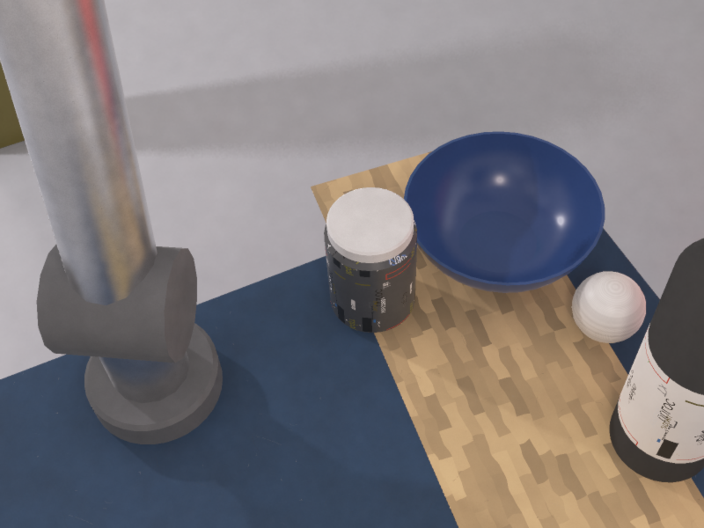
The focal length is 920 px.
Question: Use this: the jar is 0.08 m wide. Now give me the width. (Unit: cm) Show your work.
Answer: True size = 8.0 cm (as stated)
So the width is 8.0 cm.
